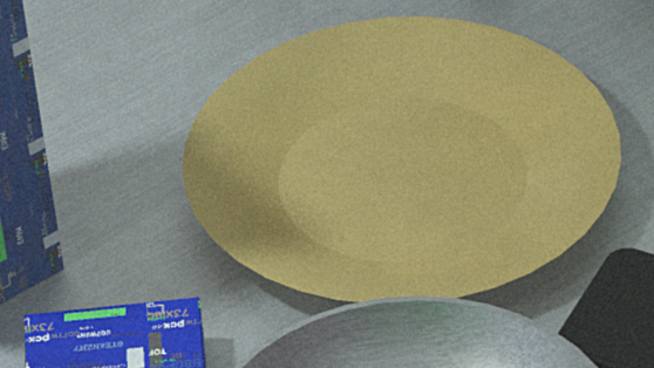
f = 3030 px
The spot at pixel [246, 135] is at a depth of 1.49m.
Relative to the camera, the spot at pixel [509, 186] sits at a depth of 1.46m.
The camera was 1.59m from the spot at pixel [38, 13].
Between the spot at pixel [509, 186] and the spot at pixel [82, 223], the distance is 0.21m.
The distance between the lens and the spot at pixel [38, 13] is 1.59m.
